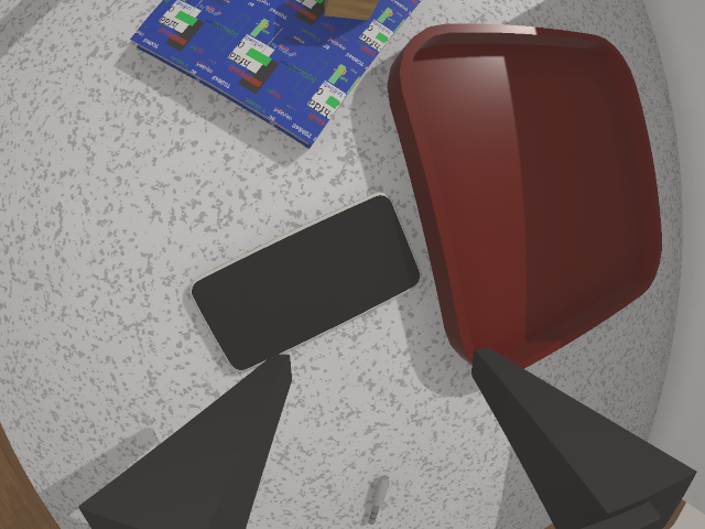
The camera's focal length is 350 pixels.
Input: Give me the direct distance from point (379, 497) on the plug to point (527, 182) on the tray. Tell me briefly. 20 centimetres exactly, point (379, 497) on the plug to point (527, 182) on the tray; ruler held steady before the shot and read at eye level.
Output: Straight line: 20 centimetres.
